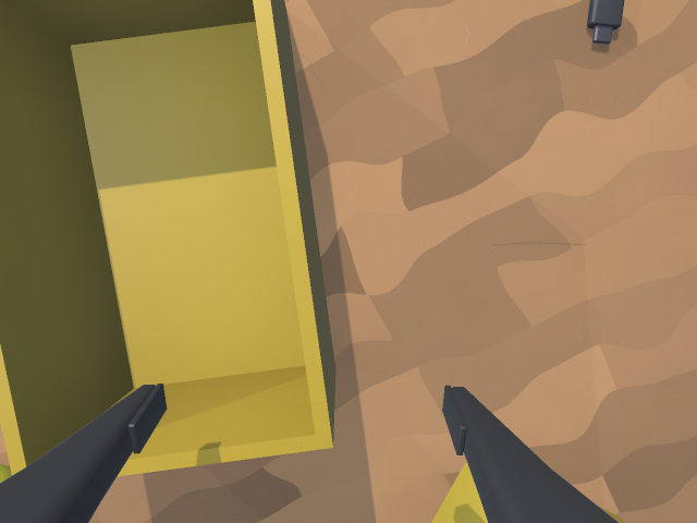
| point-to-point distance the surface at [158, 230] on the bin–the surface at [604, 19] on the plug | 0.228 metres. |
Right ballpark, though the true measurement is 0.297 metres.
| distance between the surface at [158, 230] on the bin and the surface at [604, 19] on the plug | 0.297 metres. |
